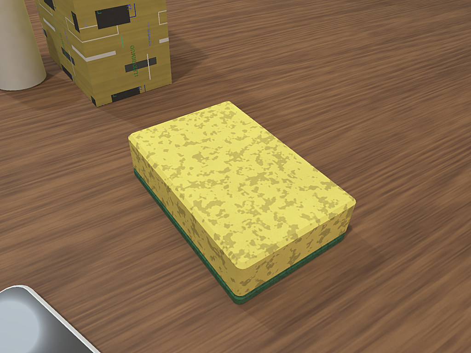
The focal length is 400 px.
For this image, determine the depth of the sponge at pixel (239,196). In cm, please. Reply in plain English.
Roughly 19.5 centimeters.

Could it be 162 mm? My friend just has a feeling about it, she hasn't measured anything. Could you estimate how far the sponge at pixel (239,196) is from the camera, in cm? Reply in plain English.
Roughly 19.5 centimeters from the viewpoint.

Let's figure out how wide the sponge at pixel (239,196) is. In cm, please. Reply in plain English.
roughly 7.7 centimeters

